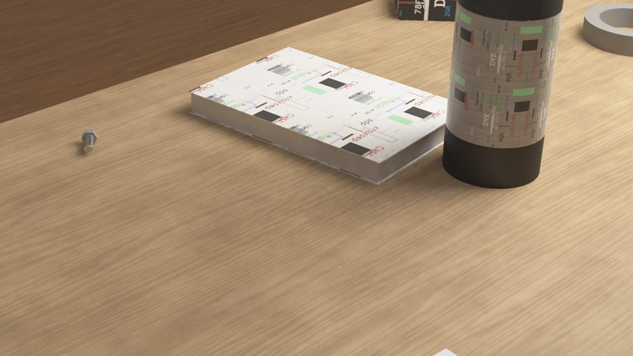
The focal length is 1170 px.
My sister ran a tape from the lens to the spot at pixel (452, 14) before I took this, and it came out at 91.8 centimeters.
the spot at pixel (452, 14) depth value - 91.8 centimeters
